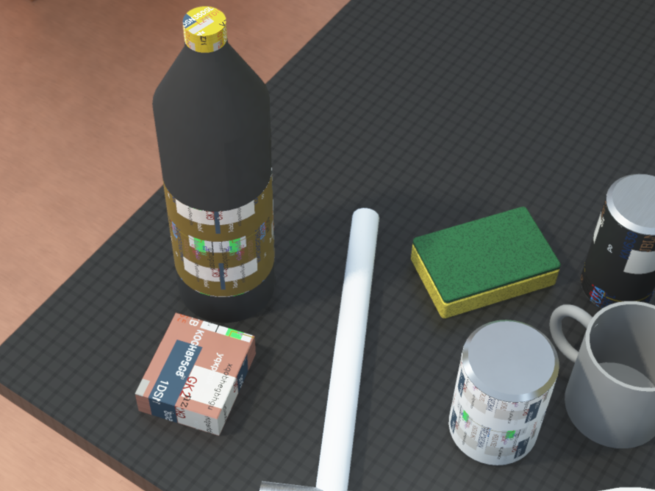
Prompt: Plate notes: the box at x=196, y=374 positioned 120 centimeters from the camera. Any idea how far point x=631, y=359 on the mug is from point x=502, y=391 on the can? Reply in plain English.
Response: I get 23 centimeters.

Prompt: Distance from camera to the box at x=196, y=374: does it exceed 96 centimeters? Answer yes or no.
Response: yes

